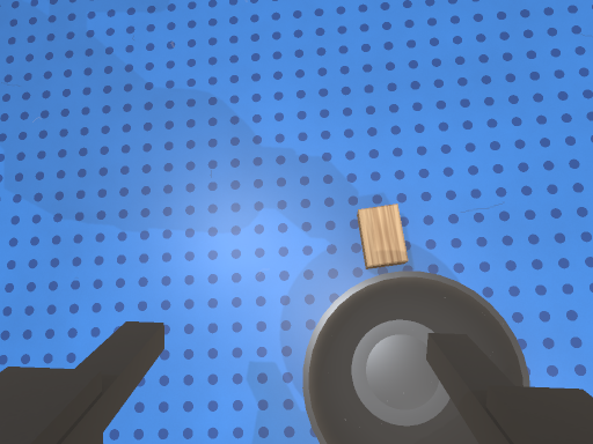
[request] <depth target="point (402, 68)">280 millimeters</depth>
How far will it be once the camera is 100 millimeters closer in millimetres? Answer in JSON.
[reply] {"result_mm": 180}
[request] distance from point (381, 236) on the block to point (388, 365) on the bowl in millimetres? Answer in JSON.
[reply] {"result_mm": 72}
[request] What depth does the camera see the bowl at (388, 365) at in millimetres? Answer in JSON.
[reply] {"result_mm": 243}
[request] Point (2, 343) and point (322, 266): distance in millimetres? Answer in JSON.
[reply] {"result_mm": 201}
